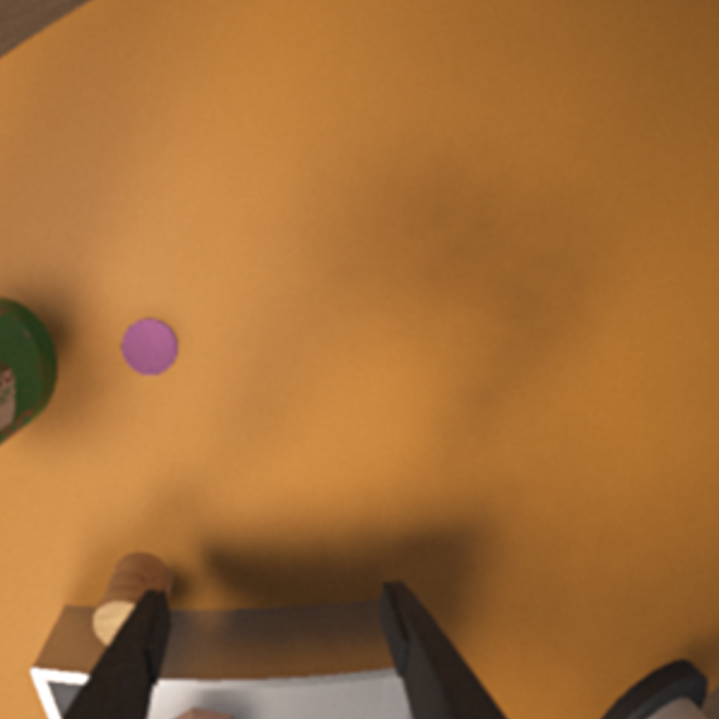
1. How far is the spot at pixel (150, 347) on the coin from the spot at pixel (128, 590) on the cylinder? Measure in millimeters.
~87 mm
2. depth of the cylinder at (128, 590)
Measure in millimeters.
~158 mm
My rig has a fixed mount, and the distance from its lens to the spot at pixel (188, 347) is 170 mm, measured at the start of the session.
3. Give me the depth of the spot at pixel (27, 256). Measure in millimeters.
~153 mm
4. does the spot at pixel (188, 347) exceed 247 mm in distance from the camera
no
